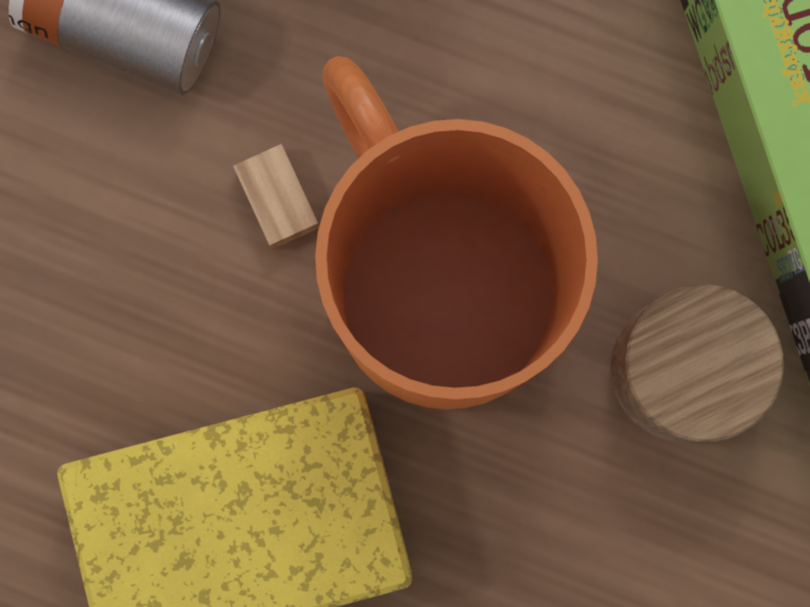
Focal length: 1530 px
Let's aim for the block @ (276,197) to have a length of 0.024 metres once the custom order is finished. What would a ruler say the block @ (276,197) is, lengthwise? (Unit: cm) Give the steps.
Distance from the camera ≈ 50.6 cm
Edge pixels: (257, 155), (295, 238)
Span in pixels = √((295 − 257)² + (238 − 155)²) = 91 px
Physical span = distance from the camera × span in pixels / focal length = 50.6 × 91 / 1530 = 3.0 cm
